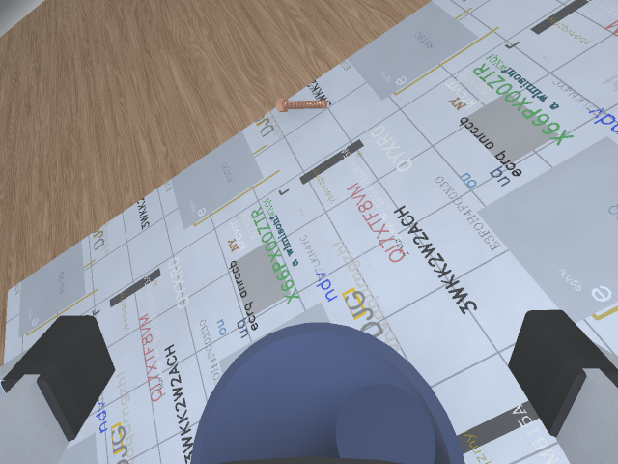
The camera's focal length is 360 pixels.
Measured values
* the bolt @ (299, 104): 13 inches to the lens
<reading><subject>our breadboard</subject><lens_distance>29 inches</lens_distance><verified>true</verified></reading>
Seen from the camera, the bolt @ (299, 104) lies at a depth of 13 inches.
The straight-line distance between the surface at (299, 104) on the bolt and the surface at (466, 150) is 6 inches.
